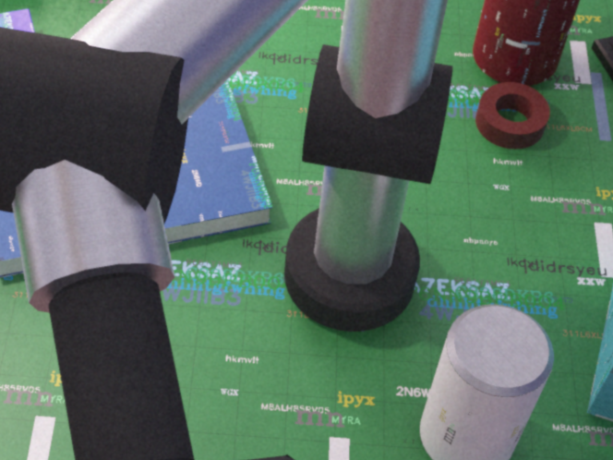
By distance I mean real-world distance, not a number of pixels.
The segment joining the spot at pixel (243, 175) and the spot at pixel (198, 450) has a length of 23 centimeters.
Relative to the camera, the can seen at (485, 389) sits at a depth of 70.5 centimeters.
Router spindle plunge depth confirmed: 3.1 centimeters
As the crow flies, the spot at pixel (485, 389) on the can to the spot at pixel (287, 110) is 36.9 centimeters.
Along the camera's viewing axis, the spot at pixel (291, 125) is 98.2 centimeters out.
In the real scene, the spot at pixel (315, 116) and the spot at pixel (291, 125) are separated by 27.2 centimeters, point to point.
